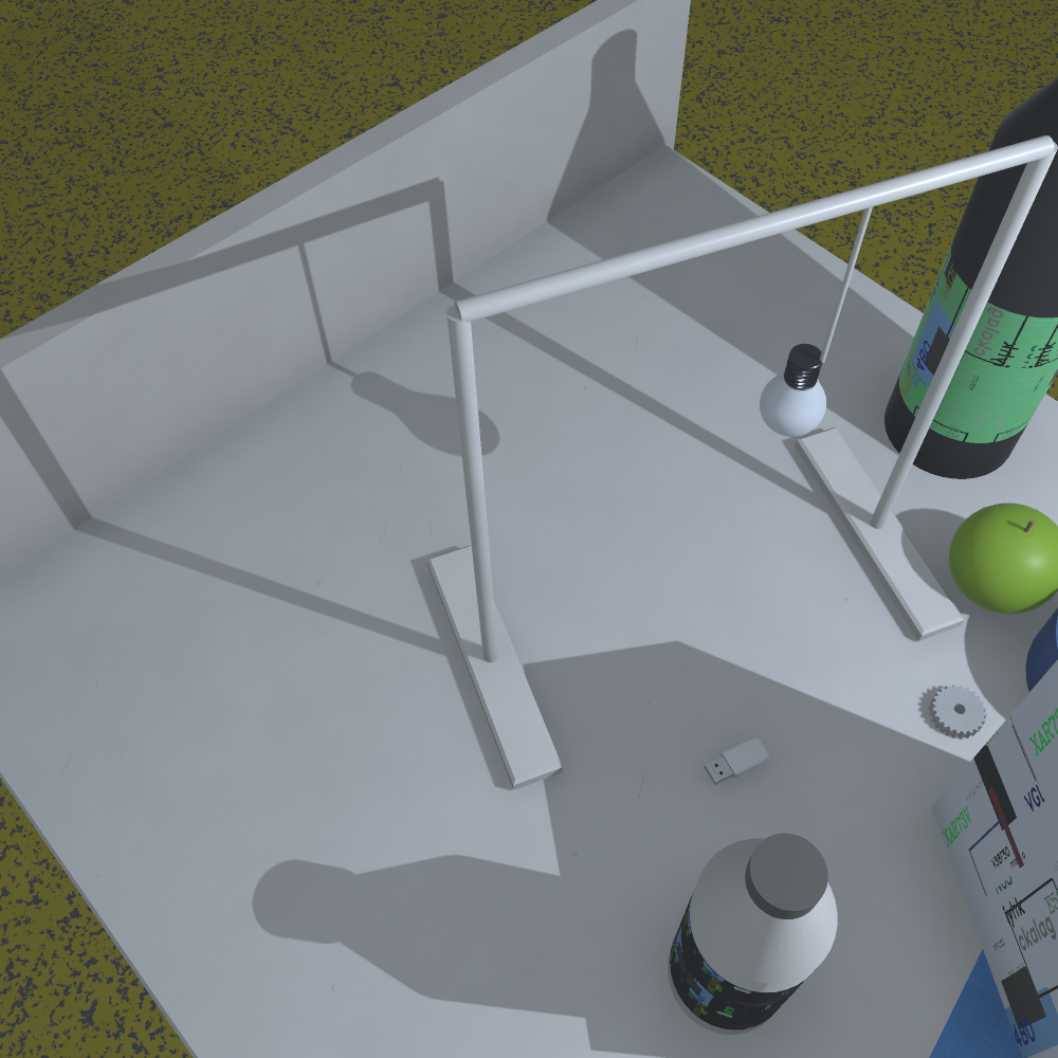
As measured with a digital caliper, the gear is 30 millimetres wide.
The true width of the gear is 30 millimetres.
